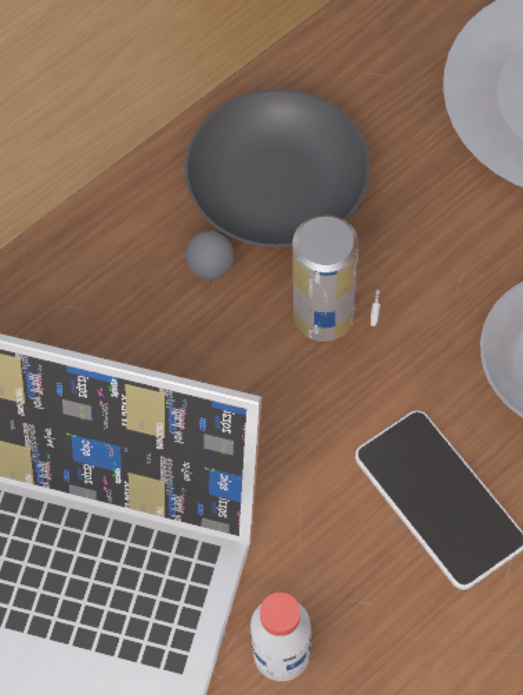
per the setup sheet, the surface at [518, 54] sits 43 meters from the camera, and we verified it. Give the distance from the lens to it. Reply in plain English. I think there's been a mix-up: it looks like 1.58 meters, not 43 meters.
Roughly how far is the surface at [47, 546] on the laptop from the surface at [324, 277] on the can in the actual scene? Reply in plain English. Just about 0.32 meters.
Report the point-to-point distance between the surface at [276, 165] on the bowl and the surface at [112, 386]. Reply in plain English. It's about 0.36 meters.
